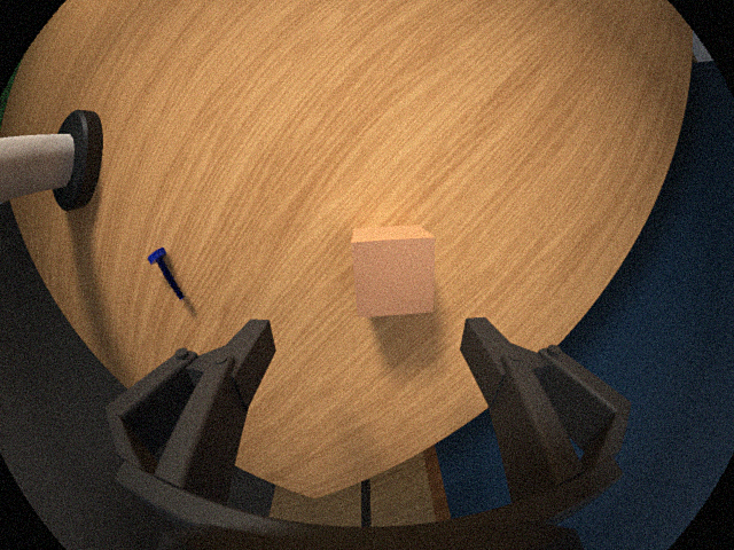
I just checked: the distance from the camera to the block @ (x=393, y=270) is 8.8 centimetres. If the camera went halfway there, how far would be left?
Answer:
It works out to 4.4 centimetres.
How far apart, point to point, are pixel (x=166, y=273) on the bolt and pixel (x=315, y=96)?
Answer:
The 3D distance between pixel (x=166, y=273) on the bolt and pixel (x=315, y=96) comes to 11.9 centimetres.
